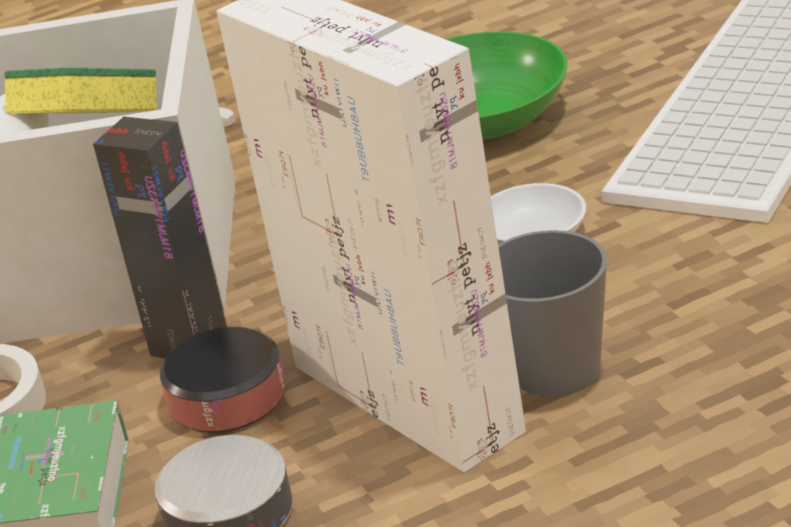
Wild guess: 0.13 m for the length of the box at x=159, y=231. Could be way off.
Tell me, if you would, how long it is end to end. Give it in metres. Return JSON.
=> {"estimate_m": 0.17}
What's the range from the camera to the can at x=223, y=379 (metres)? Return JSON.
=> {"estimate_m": 1.3}
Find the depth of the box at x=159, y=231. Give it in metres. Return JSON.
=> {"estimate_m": 1.33}
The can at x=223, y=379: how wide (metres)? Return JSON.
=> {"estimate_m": 0.08}
